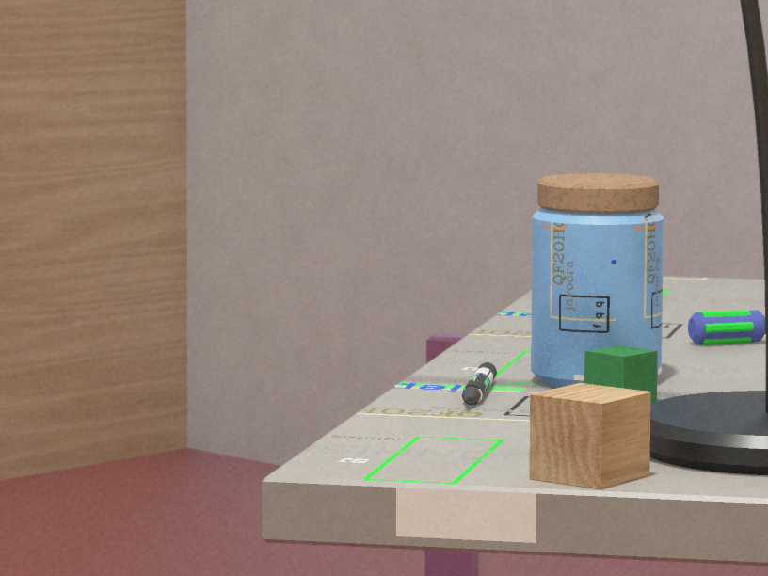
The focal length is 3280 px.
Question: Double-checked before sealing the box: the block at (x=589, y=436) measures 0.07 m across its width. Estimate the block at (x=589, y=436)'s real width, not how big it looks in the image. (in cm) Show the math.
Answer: Physical size: about 7.0 cm, as given
No estimate is needed, so the answer is 7.0 cm.
